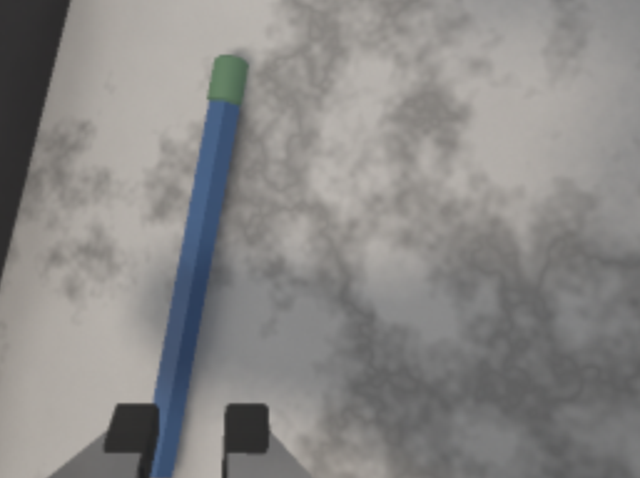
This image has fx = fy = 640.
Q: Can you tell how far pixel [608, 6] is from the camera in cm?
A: Roughly 15.3 cm.
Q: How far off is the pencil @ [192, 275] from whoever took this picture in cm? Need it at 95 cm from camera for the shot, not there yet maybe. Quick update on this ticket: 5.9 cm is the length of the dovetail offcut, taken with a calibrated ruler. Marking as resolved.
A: Looks like 16.8 cm.
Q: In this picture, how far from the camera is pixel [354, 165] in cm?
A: That's 16.8 cm.
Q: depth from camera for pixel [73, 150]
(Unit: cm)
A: I'd estimate 19.4 cm.
